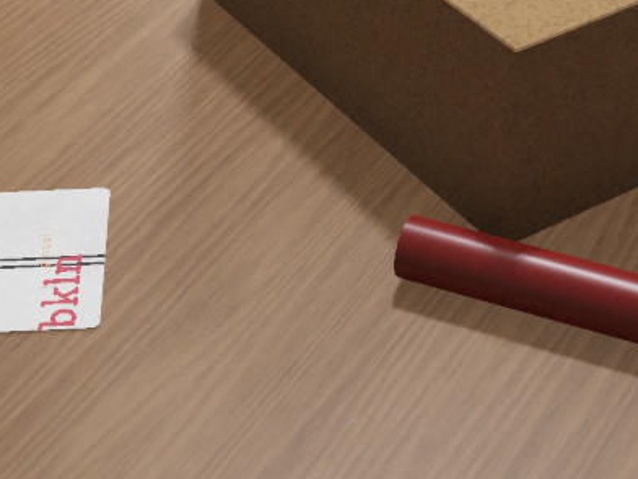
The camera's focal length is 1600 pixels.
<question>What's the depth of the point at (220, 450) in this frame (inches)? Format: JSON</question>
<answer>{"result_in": 21.9}</answer>
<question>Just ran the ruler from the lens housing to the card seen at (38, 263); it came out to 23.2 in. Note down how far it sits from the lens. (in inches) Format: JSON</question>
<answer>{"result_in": 23.2}</answer>
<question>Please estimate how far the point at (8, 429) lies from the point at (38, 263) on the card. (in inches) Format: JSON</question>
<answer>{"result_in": 3.3}</answer>
